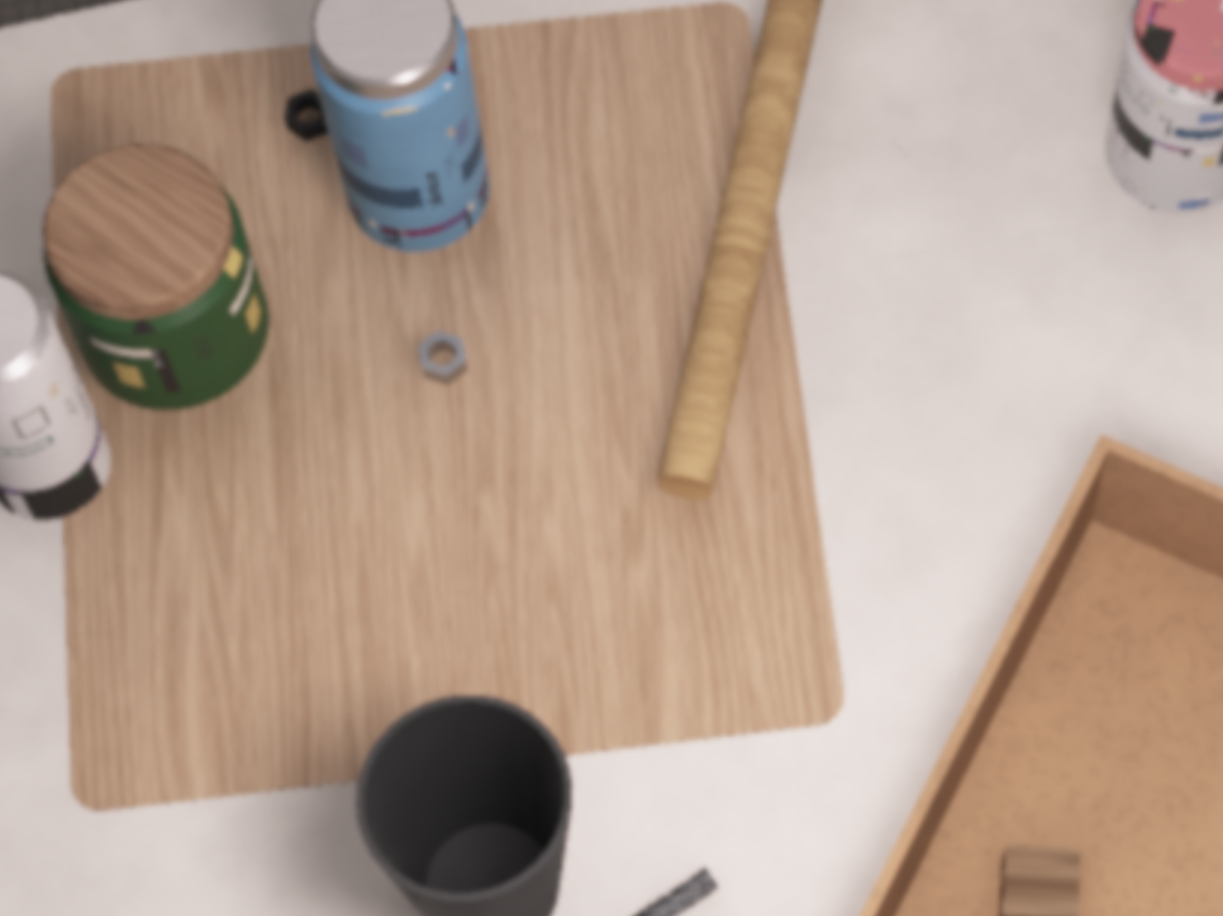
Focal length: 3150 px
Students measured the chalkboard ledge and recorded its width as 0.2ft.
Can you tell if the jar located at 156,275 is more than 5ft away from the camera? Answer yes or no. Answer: No.
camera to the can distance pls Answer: Its depth is about 4ft.
